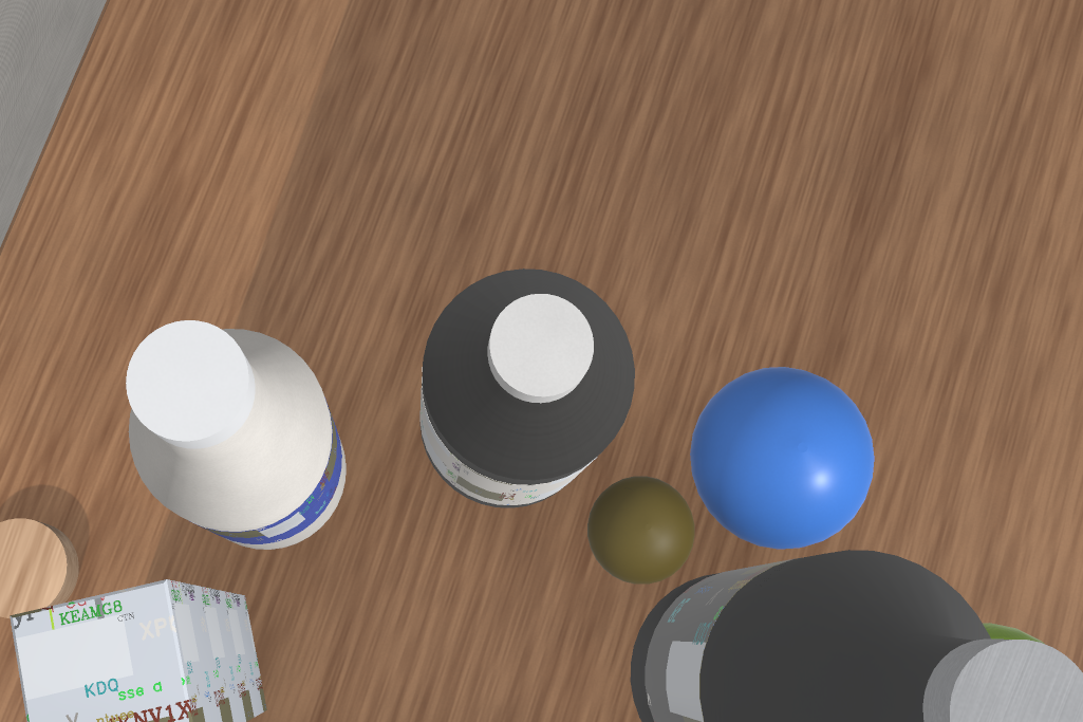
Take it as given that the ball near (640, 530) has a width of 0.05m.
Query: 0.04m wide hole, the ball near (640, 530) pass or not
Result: no
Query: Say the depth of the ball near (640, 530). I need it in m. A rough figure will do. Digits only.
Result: 0.75
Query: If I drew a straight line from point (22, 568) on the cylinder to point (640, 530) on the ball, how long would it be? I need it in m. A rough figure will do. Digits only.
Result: 0.29
